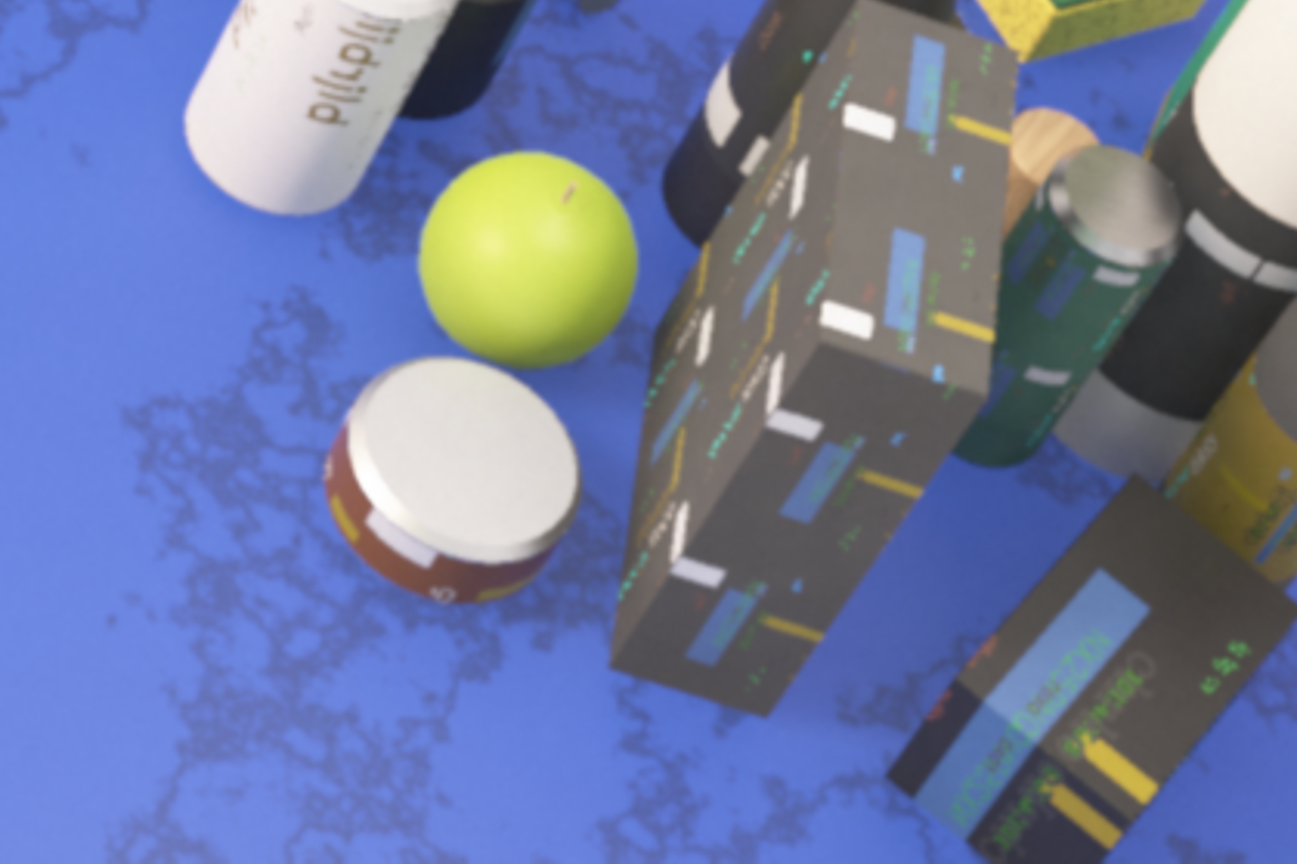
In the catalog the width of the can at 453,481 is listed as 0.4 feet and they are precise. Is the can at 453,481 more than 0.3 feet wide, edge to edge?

Yes.

